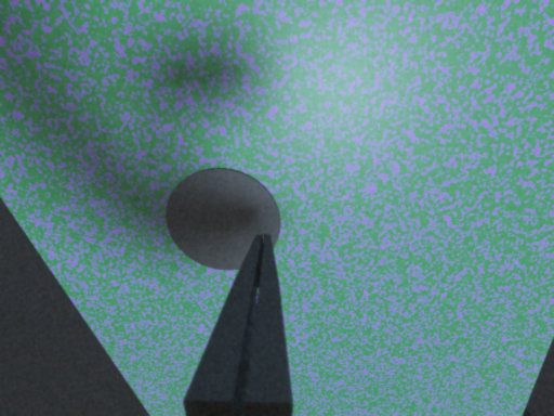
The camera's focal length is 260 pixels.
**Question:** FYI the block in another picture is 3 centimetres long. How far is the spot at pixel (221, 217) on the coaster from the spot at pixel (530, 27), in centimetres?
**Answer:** 25 centimetres

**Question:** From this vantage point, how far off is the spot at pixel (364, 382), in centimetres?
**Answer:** 32 centimetres

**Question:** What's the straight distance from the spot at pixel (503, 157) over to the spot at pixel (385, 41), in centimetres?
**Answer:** 13 centimetres

